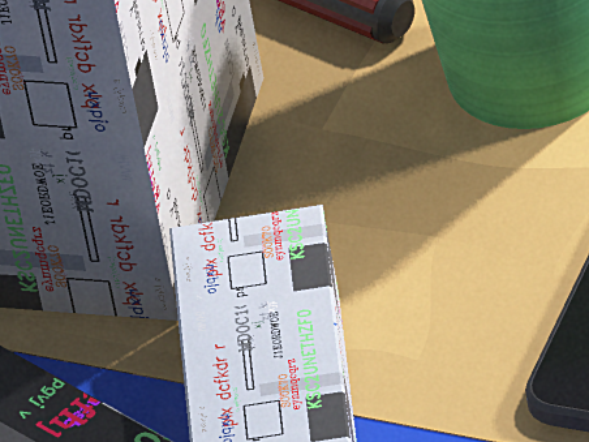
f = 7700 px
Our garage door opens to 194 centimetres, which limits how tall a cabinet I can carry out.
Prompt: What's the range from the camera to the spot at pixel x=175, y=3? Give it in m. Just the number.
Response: 2.14

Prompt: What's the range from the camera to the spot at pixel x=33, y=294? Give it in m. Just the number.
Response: 2.17

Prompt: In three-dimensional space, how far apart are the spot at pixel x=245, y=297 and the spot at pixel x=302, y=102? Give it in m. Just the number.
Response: 0.12

